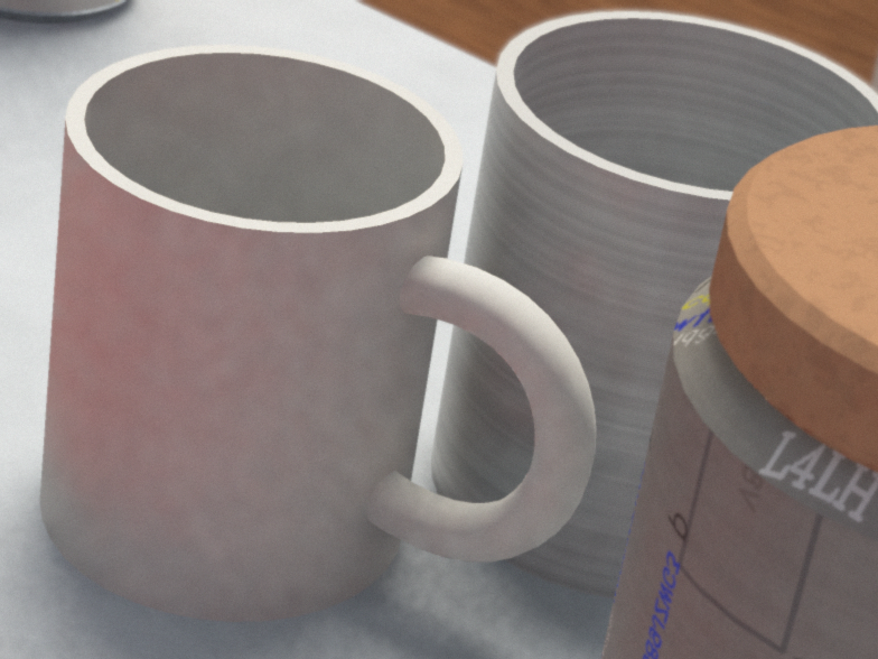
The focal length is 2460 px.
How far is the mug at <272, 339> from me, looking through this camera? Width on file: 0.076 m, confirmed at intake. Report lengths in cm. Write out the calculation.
True size ~ 7.6 cm (your figure)
Endpoints: (51, 321), (575, 356)
Size in the image = sqrt((575 - 51)**2 + (356 - 321)**2) = 525 px
Distance from the camera = focal length * true size / size in the image = 2460 * 7.6 / 525 = 35.6 cm
